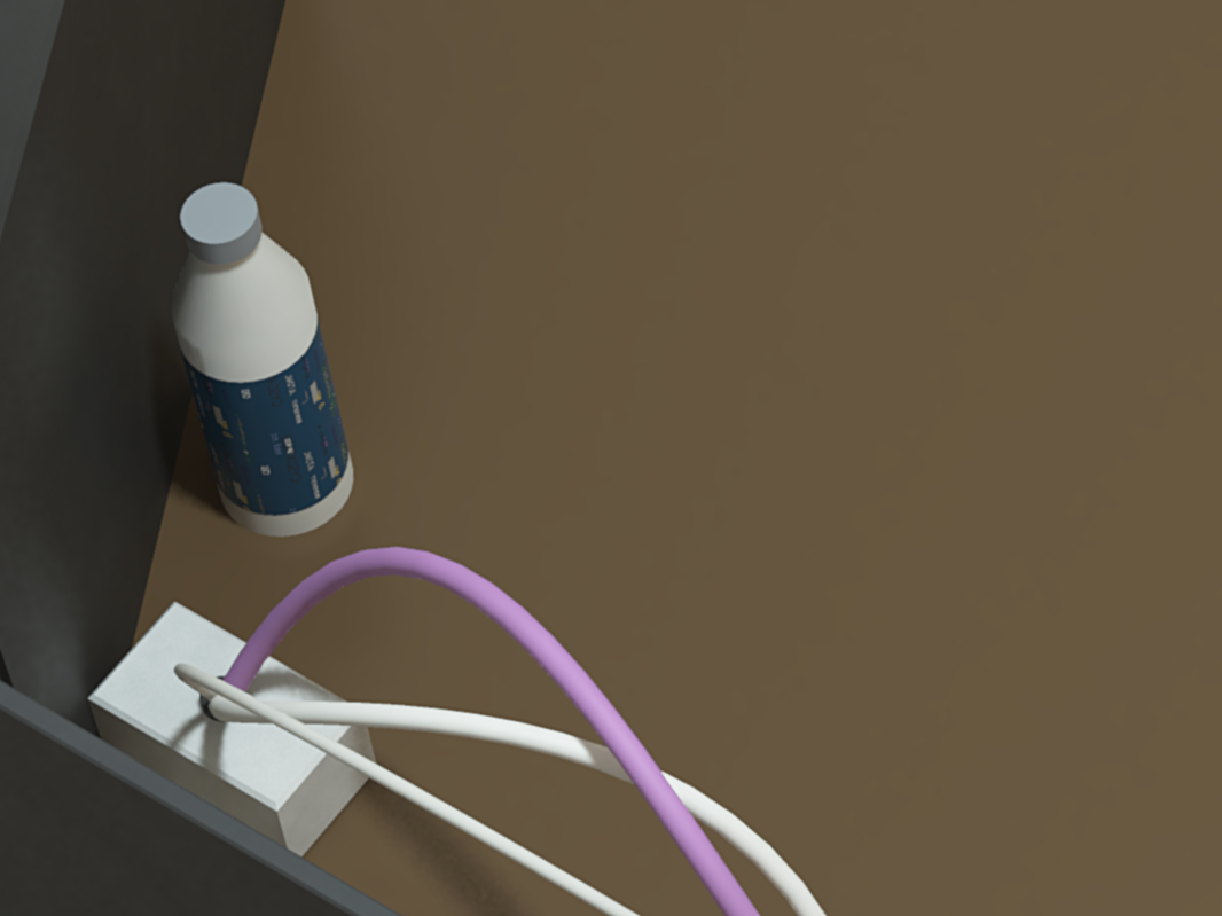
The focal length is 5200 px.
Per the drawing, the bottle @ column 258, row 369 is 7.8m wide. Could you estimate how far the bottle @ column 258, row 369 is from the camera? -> 2.05m
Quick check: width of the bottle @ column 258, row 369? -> I think there's been a mix-up: it looks like 0.06m, not 7.8m.
